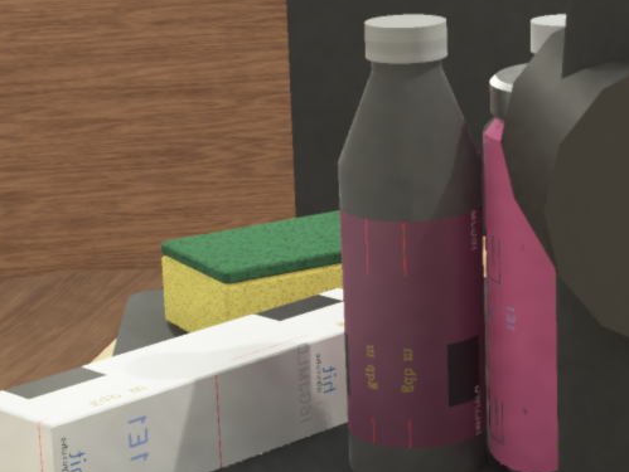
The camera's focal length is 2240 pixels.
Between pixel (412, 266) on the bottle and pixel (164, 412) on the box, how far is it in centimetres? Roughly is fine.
Approx. 11 centimetres
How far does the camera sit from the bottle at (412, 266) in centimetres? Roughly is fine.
Approx. 82 centimetres
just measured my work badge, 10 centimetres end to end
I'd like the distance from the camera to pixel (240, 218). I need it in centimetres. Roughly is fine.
Approx. 439 centimetres
